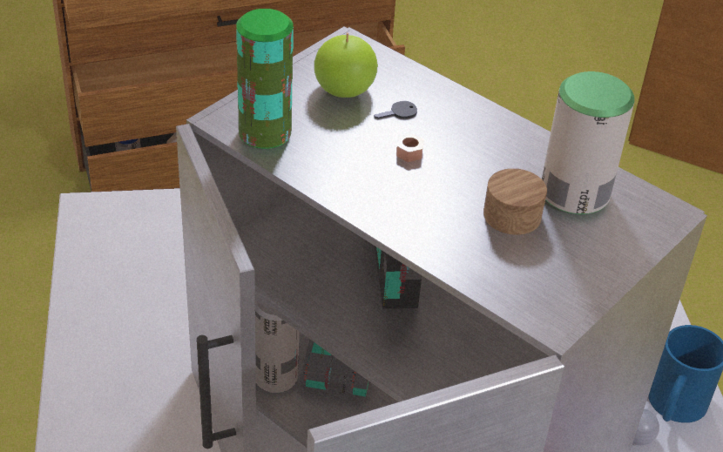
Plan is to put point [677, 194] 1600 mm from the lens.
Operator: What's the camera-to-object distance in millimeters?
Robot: Roughly 3022 mm.
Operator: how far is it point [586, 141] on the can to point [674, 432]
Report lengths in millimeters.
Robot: Roughly 509 mm.
